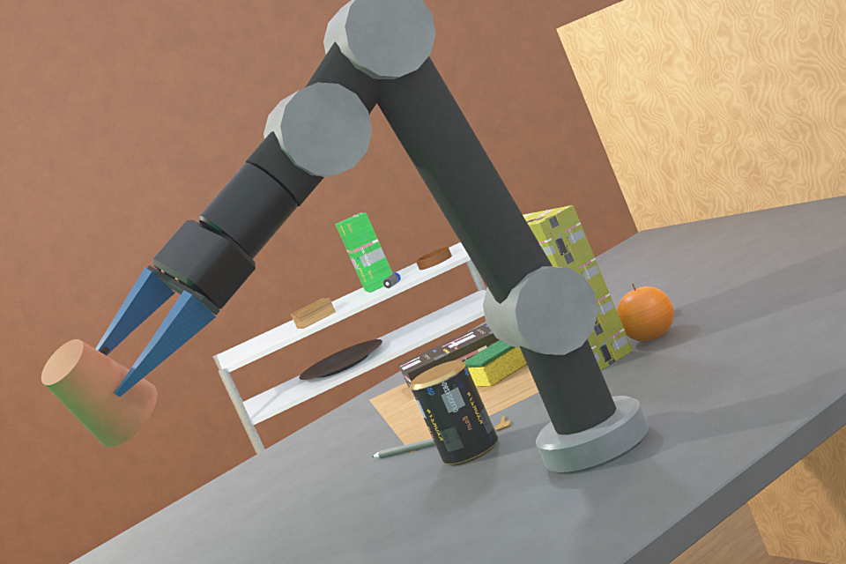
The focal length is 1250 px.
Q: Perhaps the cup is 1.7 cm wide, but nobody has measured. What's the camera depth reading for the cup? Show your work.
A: True size ≈ 6.4 cm
Edge pixels: (73, 414), (122, 365)
Size in pixels = √((122 - 73)² + (414 - 365)²) = 69 px
Depth = focal length × true size / size in pixels = 1250 × 6.4 / 69 = 115.9 cm
